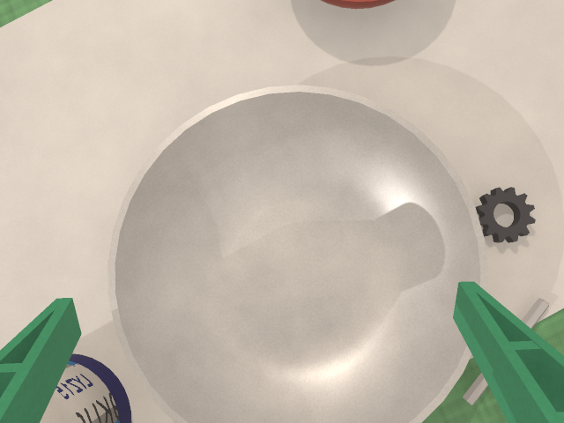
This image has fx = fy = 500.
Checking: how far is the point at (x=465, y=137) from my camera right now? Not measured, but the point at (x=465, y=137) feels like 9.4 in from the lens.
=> 9.5 in
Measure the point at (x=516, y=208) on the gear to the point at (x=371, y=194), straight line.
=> 2.6 in
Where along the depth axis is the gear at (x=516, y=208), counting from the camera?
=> 9.1 in
